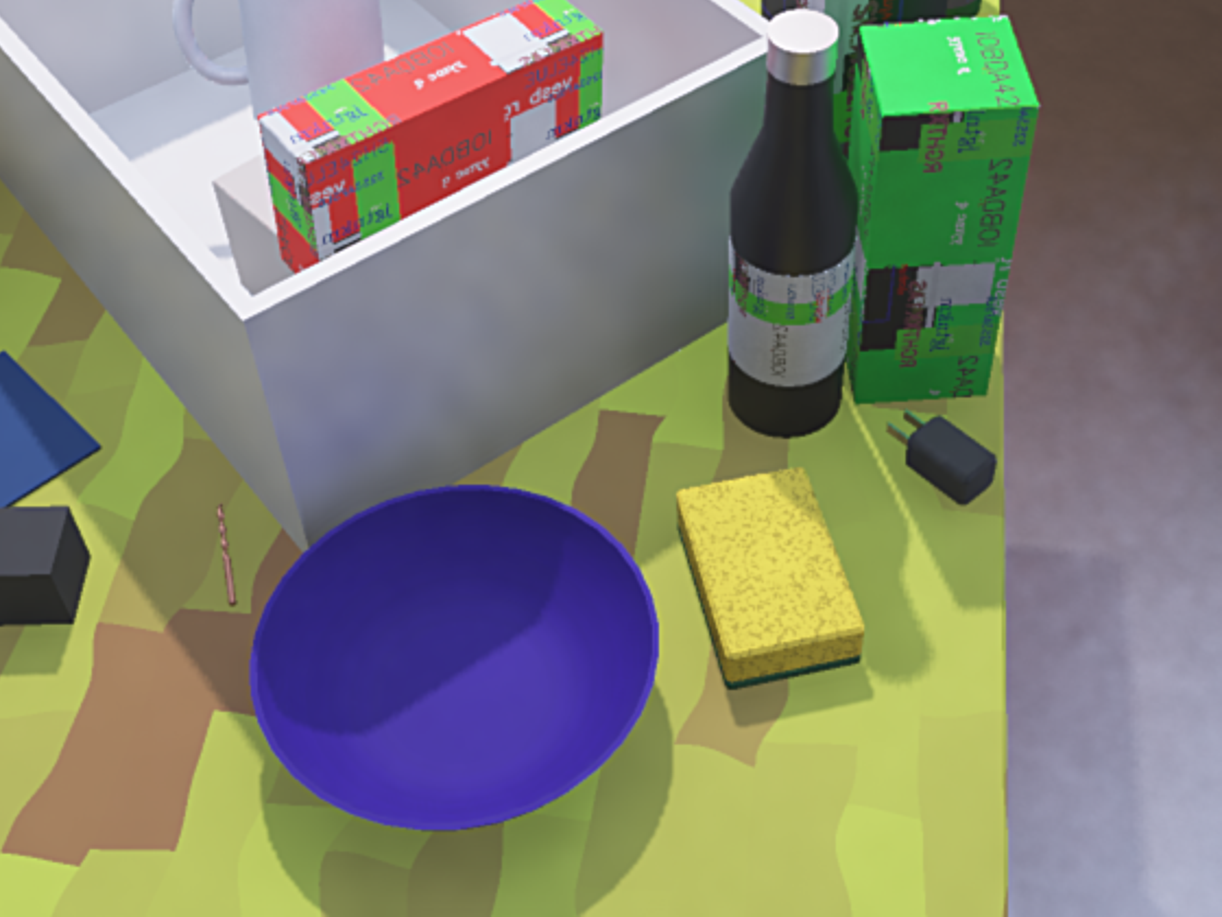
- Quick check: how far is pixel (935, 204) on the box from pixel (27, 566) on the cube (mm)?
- 450 millimeters or so.
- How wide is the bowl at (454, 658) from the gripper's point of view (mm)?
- I'd put it at 177 millimeters.
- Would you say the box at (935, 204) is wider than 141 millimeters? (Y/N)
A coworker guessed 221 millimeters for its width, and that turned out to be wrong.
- N
